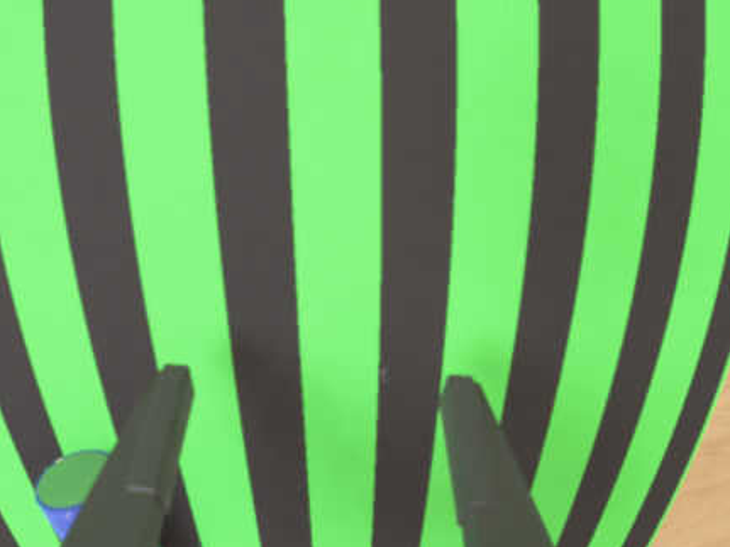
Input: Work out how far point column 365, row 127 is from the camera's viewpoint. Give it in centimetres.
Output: about 10.8 cm
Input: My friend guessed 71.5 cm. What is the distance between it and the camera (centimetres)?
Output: about 10.8 cm
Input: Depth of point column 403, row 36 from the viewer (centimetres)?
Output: about 10.2 cm
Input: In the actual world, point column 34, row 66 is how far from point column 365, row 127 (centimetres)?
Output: about 7.6 cm
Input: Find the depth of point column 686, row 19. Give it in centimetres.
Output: about 10.7 cm
